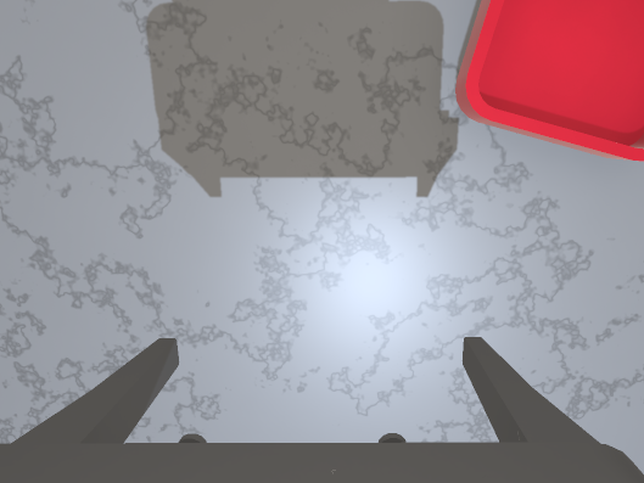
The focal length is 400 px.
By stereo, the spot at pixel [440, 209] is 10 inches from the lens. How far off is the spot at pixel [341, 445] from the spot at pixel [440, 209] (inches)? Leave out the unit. 8.1
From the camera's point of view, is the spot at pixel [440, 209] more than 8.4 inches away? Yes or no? yes
